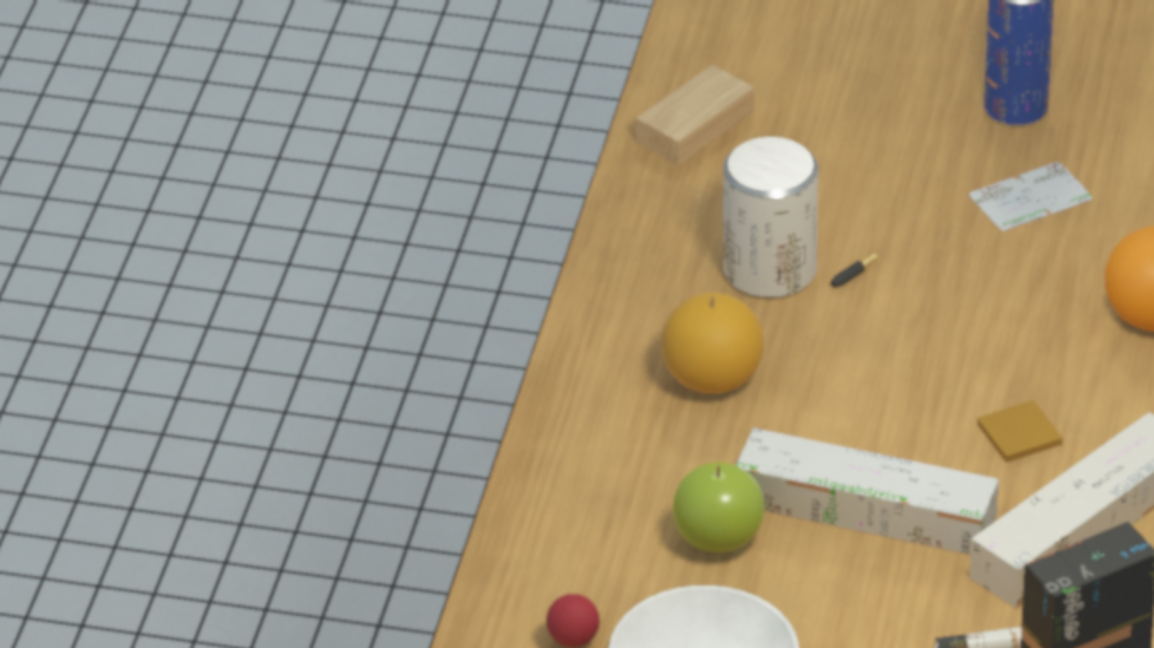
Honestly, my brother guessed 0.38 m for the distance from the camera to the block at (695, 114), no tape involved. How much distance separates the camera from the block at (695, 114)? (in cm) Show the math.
Actual span ≈ 5.2 cm
Opposite edges: (677, 90), (712, 139)
Span in pixels = √((712 - 677)² + (139 - 90)²) = 60 px
Focal length ≈ 5150 px
Depth = focal length · actual span / span in pixels = 5150 · 5.2 / 60 = 446.3 cm
